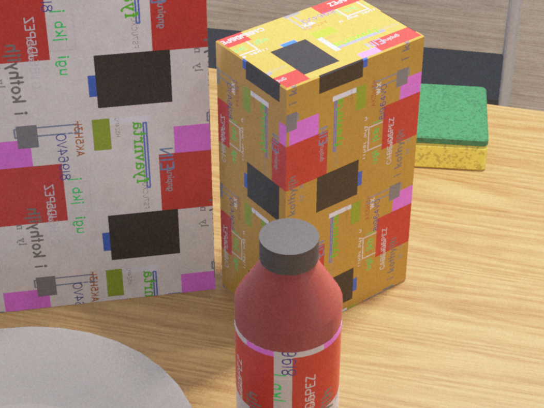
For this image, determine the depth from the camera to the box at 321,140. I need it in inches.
28.5
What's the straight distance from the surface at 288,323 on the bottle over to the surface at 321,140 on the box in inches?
4.5
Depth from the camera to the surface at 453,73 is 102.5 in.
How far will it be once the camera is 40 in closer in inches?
62.5
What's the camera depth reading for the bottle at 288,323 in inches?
26.1
